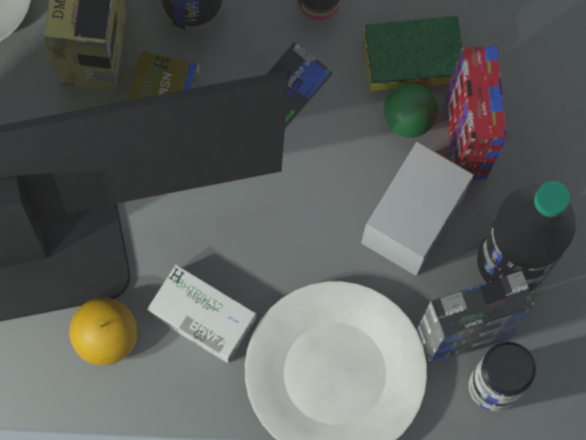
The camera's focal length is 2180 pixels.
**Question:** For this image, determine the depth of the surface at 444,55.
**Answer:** 2.3 m

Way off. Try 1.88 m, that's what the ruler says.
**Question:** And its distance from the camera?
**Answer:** 1.88 m

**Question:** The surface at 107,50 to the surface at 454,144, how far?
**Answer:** 0.31 m

